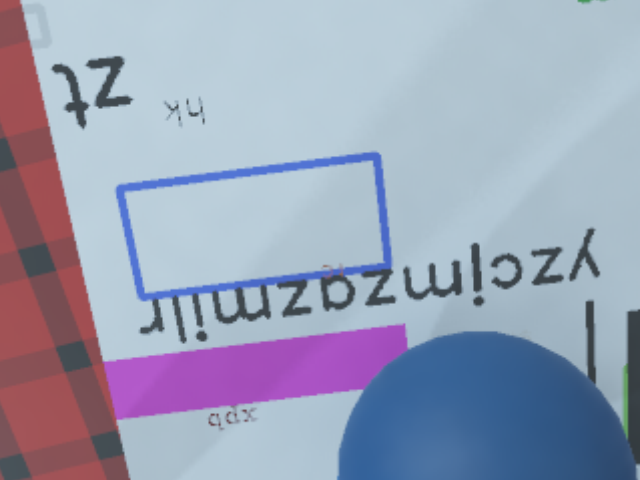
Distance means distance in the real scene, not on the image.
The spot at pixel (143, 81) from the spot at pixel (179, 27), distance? ~0.009 m
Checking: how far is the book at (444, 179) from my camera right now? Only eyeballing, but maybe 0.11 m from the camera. ~0.108 m
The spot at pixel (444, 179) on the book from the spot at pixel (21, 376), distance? ~0.101 m
